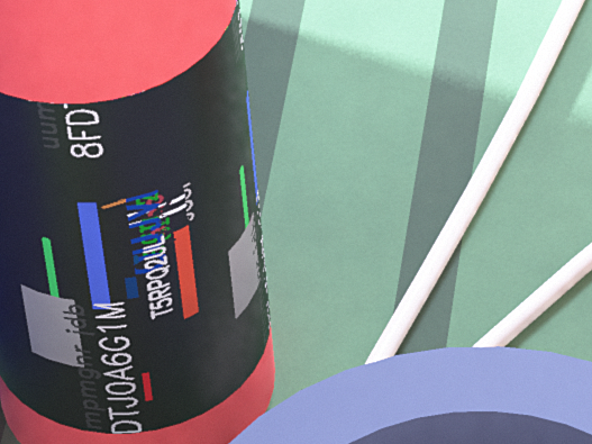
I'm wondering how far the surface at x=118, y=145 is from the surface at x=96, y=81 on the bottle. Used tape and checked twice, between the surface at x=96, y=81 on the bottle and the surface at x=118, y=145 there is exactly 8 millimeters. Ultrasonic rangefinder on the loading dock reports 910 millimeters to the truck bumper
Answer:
8 millimeters
